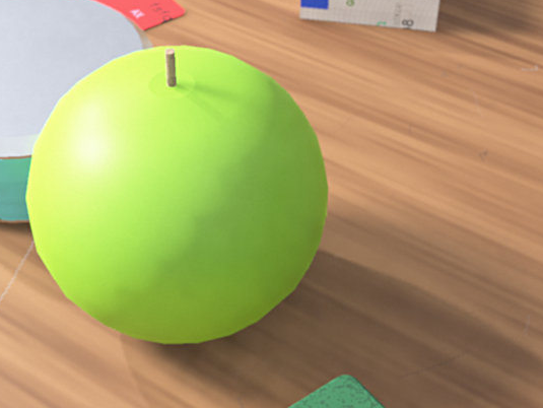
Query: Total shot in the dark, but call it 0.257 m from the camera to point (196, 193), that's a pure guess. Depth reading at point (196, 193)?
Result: 0.256 m
